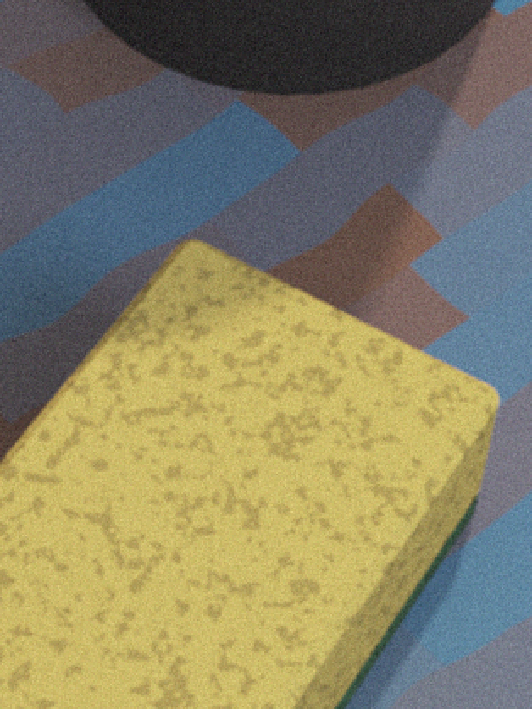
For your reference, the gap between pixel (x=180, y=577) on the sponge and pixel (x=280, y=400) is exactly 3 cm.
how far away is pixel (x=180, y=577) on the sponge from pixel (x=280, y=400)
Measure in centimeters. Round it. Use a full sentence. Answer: The straight-line distance between pixel (x=180, y=577) on the sponge and pixel (x=280, y=400) is 3 cm.
